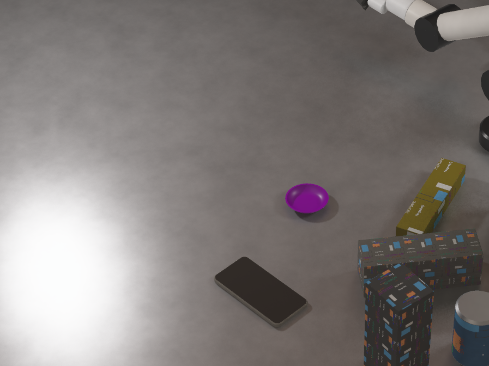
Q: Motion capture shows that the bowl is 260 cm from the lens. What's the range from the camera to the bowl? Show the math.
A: Distance from the camera = 260.0 cm (from the question)
Answer: 260.0 cm
